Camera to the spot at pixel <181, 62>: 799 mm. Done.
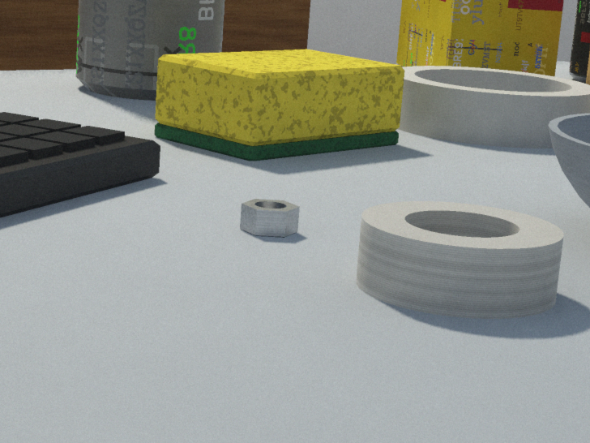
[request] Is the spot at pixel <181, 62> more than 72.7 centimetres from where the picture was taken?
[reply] Yes.
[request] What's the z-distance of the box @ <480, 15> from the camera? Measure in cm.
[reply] 112.2 centimetres from the camera.
